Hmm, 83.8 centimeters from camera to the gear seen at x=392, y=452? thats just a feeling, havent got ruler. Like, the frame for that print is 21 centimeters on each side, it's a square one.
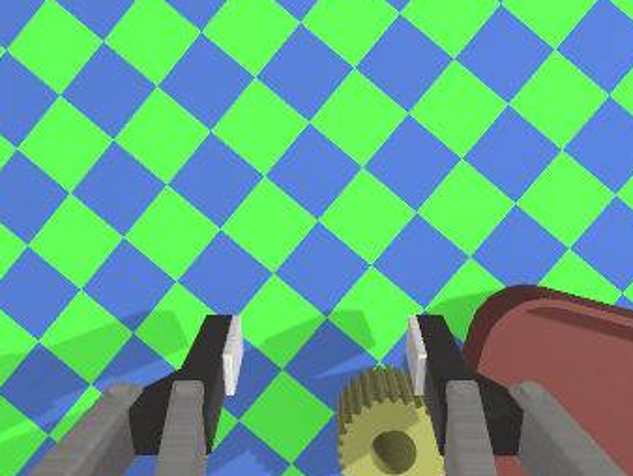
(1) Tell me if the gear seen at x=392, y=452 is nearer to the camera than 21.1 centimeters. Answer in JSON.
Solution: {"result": true}
